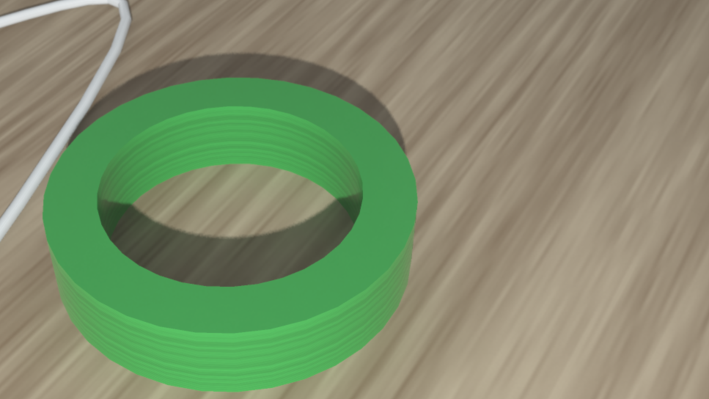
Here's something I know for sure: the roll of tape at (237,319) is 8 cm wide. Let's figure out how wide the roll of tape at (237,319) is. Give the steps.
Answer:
True span = 8.0 cm (from the question)
So the width is 8.0 cm.
